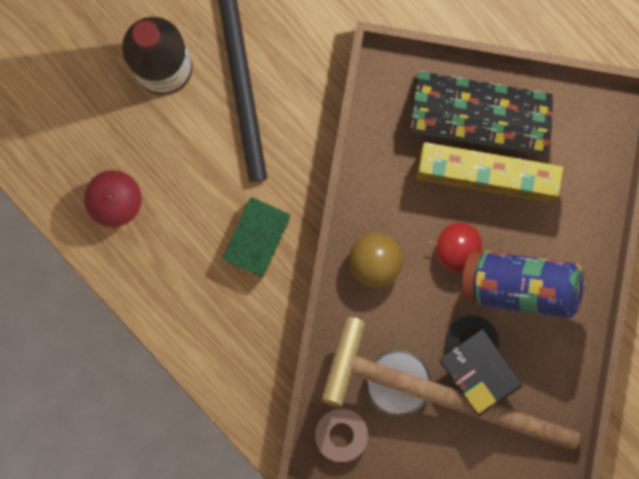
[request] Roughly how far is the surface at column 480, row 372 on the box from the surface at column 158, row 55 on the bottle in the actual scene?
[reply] About 0.58 m.
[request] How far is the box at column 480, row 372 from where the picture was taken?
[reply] Around 2.68 m.
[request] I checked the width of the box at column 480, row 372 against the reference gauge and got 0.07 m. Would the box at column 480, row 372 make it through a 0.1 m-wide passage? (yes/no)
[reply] Yes
